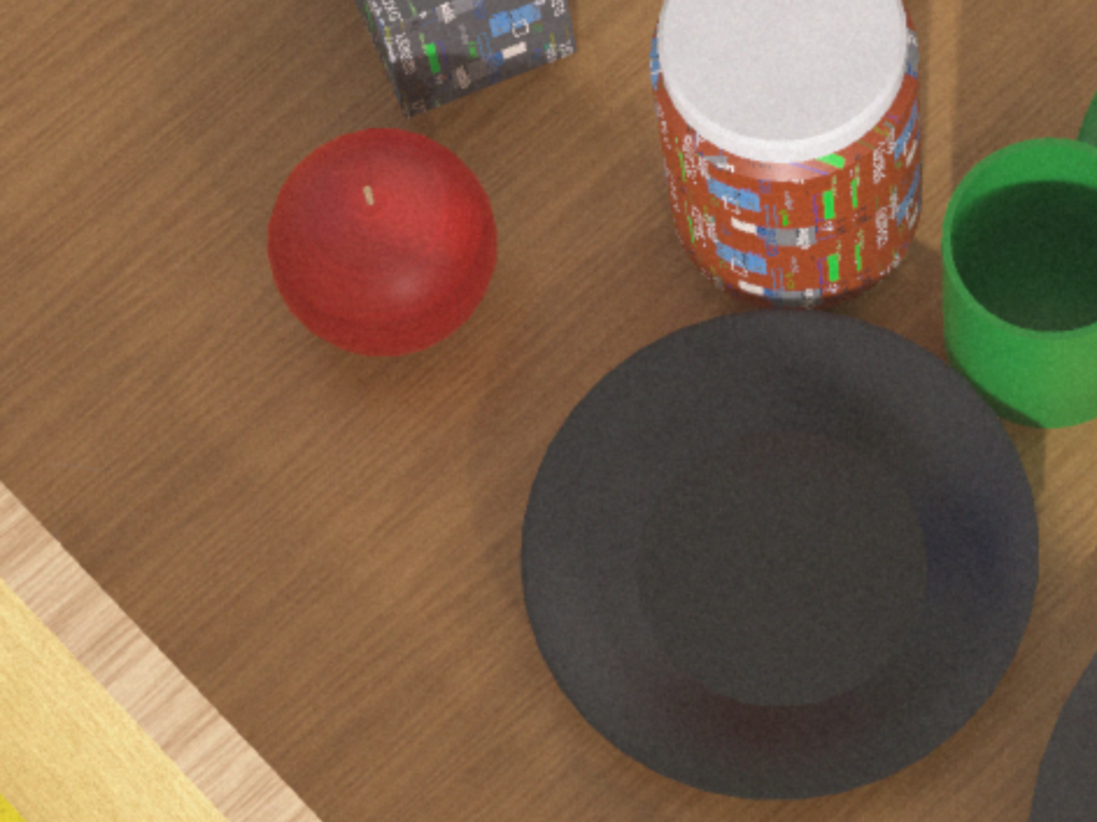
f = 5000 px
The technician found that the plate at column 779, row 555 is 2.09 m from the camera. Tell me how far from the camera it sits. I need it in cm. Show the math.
Distance from the camera = 209.0 cm (given)
There's nothing to calculate: the depth is 209.0 cm.
